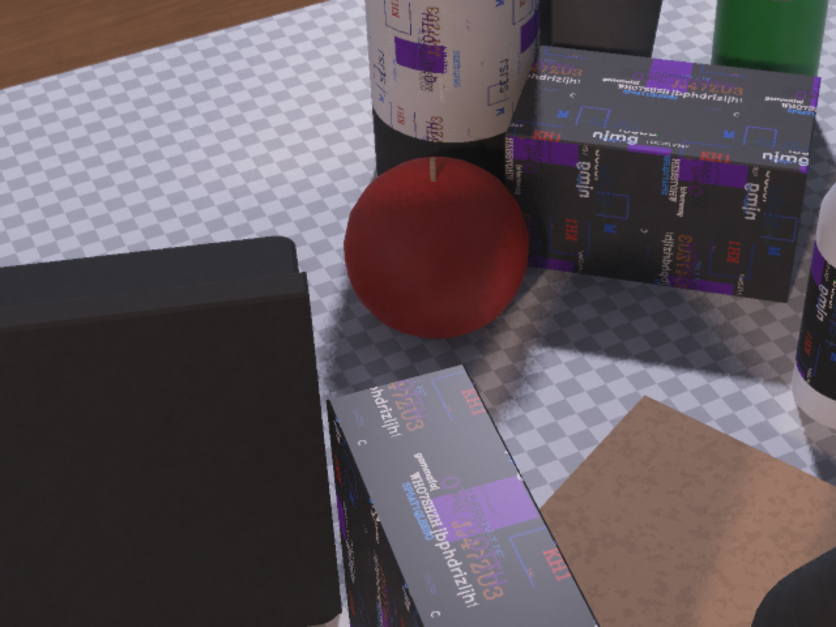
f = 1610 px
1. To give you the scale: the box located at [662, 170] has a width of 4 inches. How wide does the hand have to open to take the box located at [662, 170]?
4 inches.
